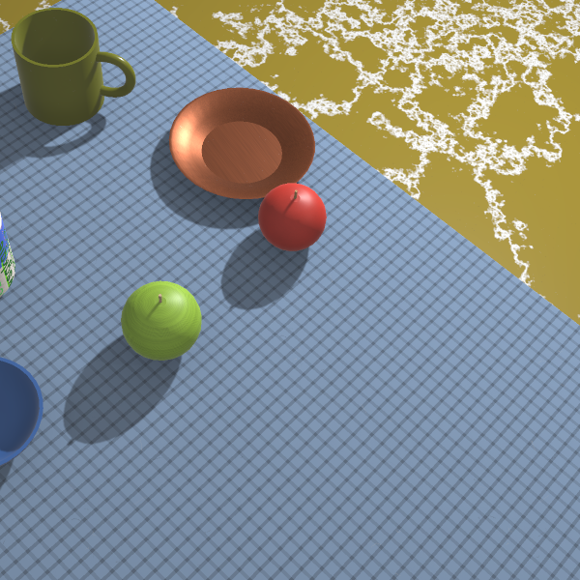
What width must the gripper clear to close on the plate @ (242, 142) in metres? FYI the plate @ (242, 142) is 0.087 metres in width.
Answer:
0.087 metres
